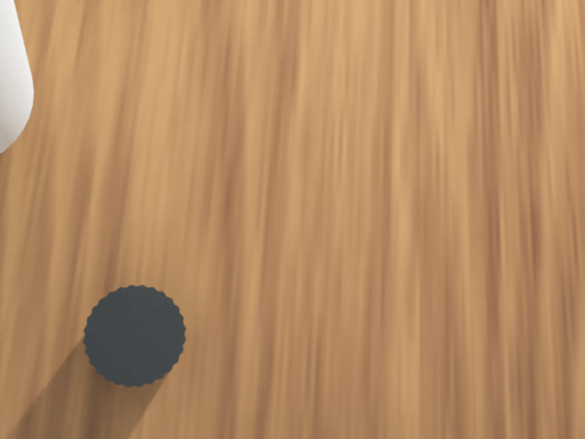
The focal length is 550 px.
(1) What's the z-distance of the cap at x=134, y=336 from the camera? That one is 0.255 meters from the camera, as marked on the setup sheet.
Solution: 0.255 meters
